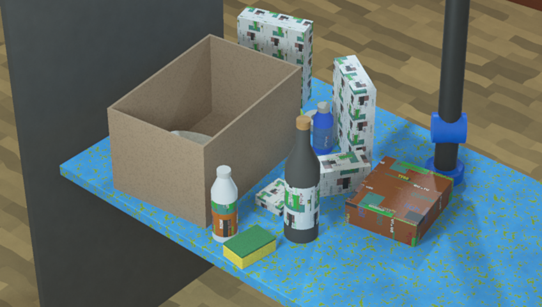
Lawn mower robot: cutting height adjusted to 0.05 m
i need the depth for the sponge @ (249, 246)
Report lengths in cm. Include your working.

True span ~ 7.1 cm
Opposite edges: (241, 232), (257, 260)
Apparent span = sqrt((257 - 241)**2 + (260 - 232)**2) = 32 px
Focal length ~ 1330 px
Distance from the camera = focal length * true span / apparent span = 1330 * 7.1 / 32 = 295.1 cm
